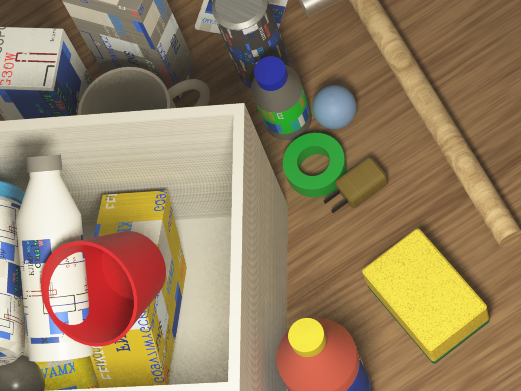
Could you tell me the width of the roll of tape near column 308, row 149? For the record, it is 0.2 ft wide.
0.2 ft
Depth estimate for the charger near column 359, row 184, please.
Approximately 6 ft
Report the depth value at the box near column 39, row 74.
Approximately 5.9 ft
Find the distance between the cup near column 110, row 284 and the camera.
Approximately 5.5 ft
